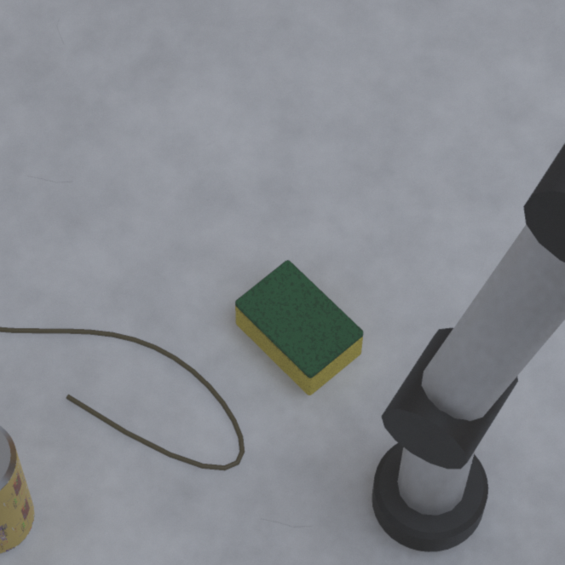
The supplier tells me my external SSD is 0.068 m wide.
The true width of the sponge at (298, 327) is 0.07 m.
